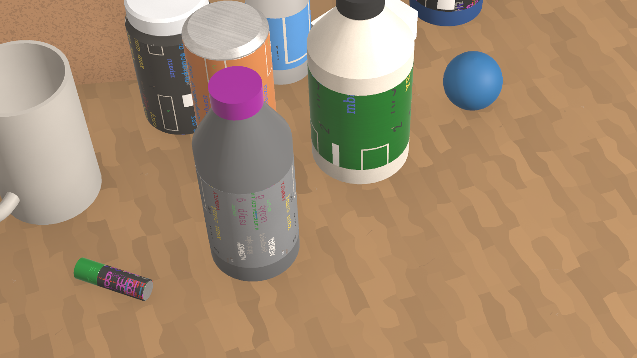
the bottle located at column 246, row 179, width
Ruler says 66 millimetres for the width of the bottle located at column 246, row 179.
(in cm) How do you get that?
True span = 6.6 cm (as stated)
There's nothing to calculate: the width is 6.6 cm.
